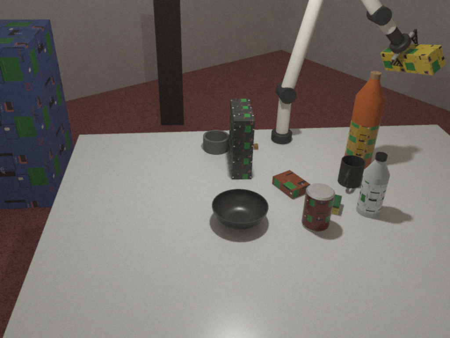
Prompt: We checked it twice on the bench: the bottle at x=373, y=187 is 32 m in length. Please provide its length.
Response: Roughly 0.189 m. The 32 m figure must have the wrong number or unit.

